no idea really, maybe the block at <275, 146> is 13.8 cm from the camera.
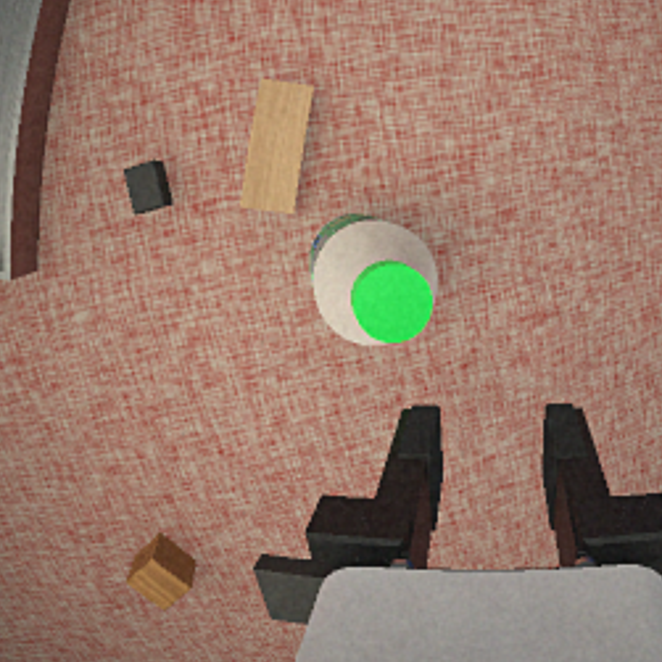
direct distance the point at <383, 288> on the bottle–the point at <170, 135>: 19.6 cm
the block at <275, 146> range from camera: 30.7 cm
